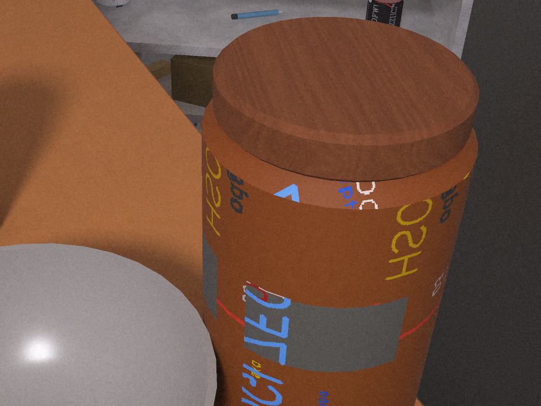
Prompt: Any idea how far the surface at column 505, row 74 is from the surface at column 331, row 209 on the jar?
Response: 219.7 cm

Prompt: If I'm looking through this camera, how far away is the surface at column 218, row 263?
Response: 24.1 cm

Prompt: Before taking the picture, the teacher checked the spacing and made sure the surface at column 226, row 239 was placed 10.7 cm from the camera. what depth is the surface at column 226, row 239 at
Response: 10.7 cm

